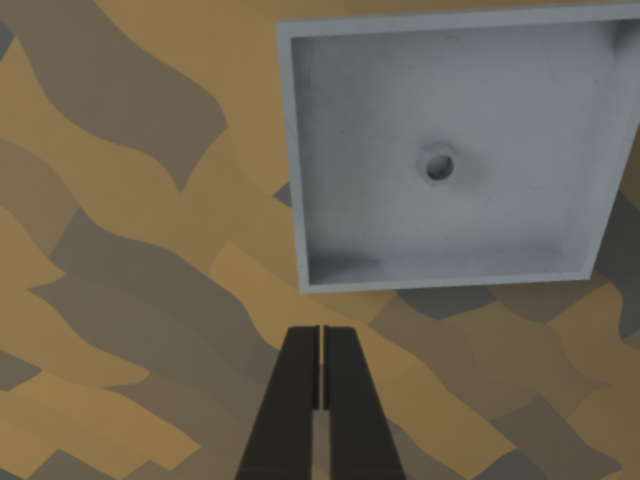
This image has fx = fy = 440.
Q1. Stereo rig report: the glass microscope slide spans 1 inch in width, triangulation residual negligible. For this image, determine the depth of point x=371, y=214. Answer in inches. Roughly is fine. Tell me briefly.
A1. Approximately 6 inches.

